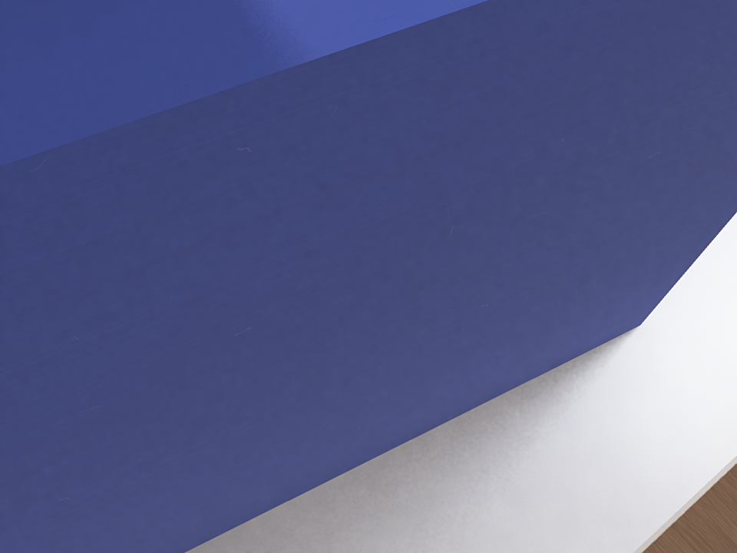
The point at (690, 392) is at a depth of 33 inches.
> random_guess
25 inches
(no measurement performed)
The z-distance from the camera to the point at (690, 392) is 33 inches.
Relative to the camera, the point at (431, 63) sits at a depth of 19 inches.
